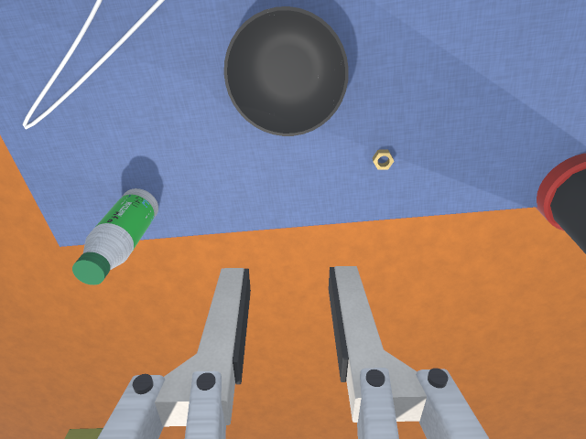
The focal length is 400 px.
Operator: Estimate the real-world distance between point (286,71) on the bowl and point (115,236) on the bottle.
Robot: 0.235 metres
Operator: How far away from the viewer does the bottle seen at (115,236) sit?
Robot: 0.402 metres
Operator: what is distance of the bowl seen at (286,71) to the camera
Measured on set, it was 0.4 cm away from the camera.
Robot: 0.4 cm can't be right. It looks like about 0.395 metres.
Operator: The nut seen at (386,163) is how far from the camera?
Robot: 0.439 metres
